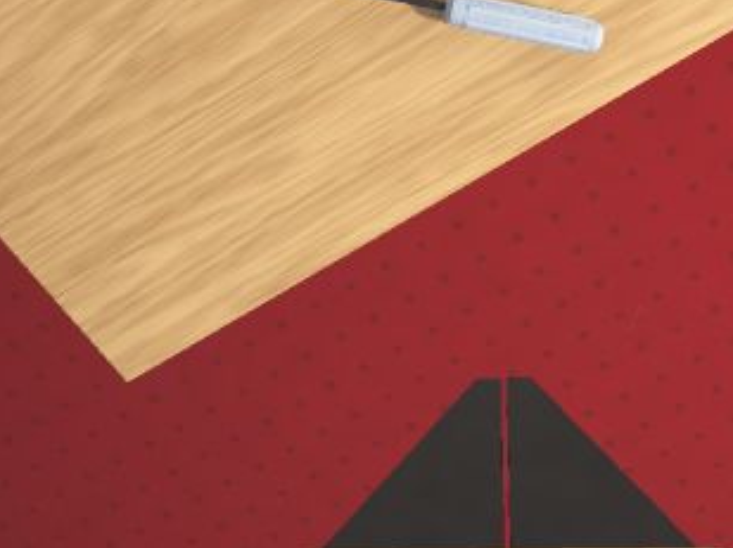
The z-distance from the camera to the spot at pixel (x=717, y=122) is 111 centimeters.
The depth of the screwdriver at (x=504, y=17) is 39 centimeters.
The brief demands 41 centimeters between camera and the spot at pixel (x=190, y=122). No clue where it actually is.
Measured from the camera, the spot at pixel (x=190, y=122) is 45 centimeters away.
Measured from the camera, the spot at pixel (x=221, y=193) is 46 centimeters away.
